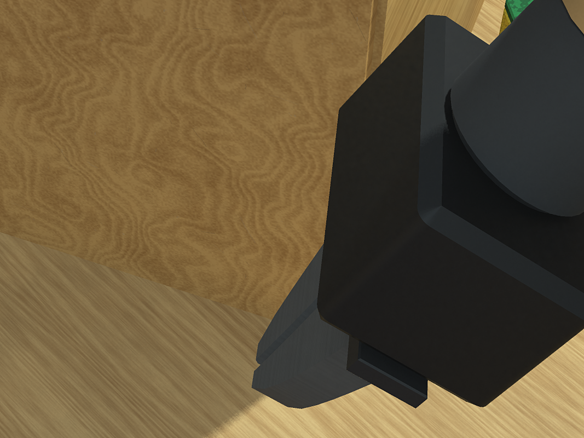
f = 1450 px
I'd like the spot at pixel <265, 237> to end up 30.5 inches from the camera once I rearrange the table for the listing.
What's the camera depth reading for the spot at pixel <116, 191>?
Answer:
~25.6 inches.
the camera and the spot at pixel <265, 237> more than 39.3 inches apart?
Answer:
No.
